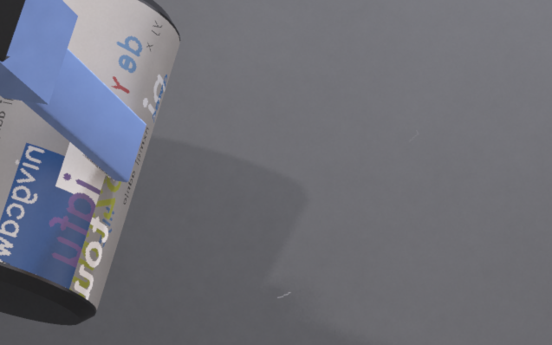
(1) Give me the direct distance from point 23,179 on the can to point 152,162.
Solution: Between point 23,179 on the can and point 152,162, the distance is 14.5 cm.
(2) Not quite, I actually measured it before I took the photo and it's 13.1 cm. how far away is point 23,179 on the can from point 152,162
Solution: In the real scene, point 23,179 on the can and point 152,162 are separated by 13.1 cm, point to point.
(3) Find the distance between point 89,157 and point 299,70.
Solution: The segment joining point 89,157 and point 299,70 has a length of 17.4 cm.
